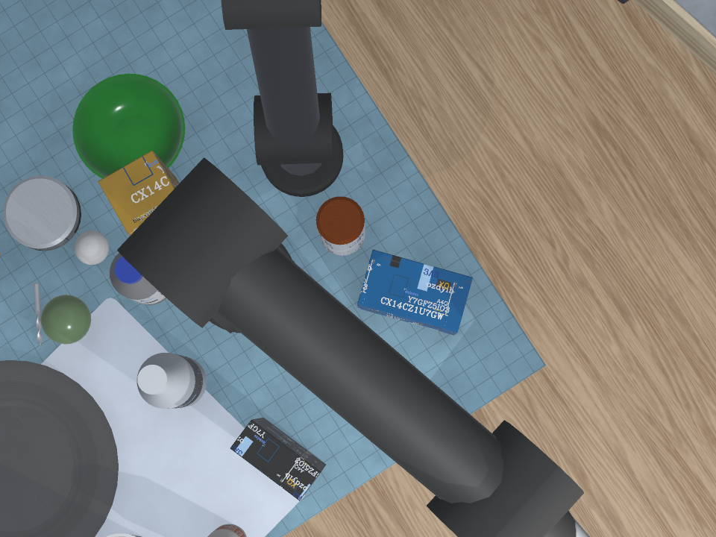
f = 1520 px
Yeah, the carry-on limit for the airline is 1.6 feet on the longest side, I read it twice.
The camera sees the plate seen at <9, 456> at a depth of 5.8 feet.
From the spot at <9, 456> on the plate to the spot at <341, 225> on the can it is 1.6 feet.
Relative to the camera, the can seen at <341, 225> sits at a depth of 5.4 feet.
